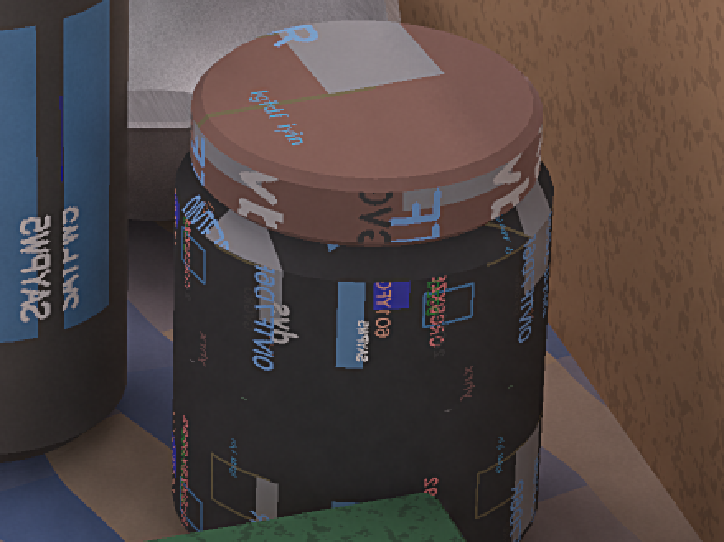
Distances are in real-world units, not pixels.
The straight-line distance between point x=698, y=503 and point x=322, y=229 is 115 mm.
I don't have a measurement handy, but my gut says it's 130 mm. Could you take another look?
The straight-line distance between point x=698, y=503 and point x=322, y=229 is 115 mm.
